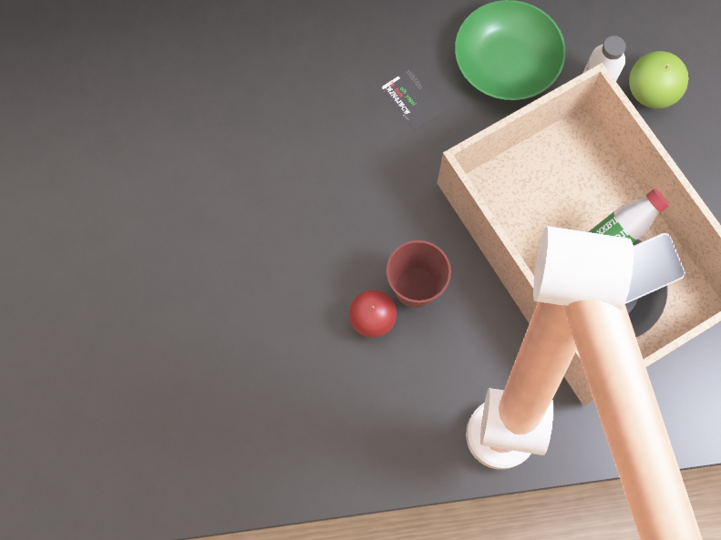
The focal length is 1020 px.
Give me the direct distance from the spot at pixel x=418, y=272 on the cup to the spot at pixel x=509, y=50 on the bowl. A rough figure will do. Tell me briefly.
About 38cm apart.
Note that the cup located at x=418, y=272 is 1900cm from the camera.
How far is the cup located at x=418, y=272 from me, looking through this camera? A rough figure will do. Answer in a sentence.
I think there's been a mix-up: it looks like 144cm, not 1900cm.
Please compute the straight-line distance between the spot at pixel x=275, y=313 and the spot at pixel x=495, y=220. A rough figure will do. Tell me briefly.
About 34cm.
